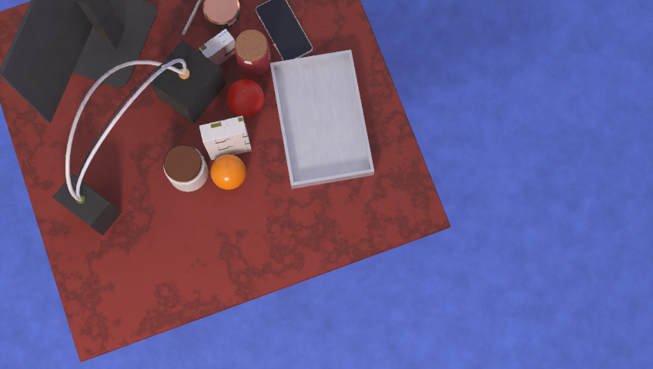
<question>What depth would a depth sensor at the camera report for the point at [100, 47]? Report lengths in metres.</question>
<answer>Estimated at 2.22 m.</answer>
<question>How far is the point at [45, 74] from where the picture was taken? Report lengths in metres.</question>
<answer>1.94 m, roughly.</answer>
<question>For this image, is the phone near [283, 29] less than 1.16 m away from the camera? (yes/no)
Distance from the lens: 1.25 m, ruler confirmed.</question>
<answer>No</answer>
